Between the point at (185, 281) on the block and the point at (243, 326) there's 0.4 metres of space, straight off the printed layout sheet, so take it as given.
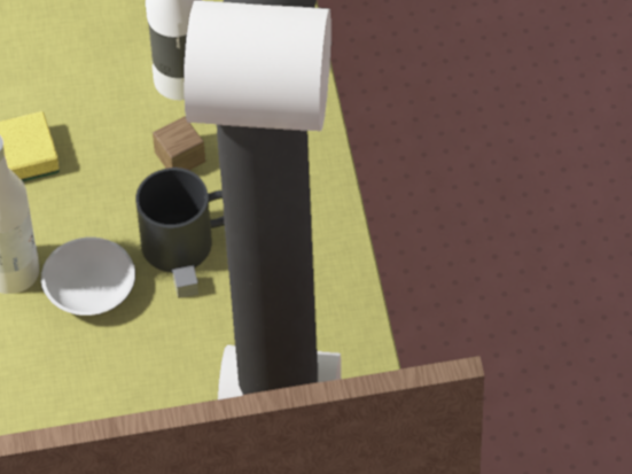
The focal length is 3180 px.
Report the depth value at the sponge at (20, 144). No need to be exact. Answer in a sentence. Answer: The sponge at (20, 144) sits 3.3 metres from the camera.
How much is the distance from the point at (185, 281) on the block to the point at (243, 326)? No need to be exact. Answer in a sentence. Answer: Between the point at (185, 281) on the block and the point at (243, 326), the distance is 0.4 metres.
